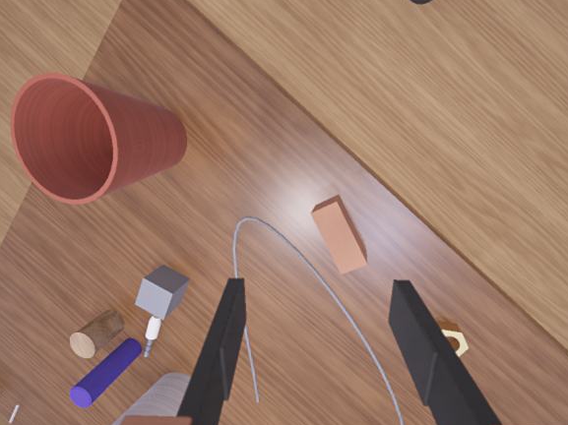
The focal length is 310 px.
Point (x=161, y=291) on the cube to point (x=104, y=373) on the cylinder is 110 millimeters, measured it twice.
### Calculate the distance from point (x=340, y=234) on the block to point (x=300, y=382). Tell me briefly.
Straight line: 181 millimeters.

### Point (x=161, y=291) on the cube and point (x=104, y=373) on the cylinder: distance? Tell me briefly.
Based on your figure, 110 millimeters.

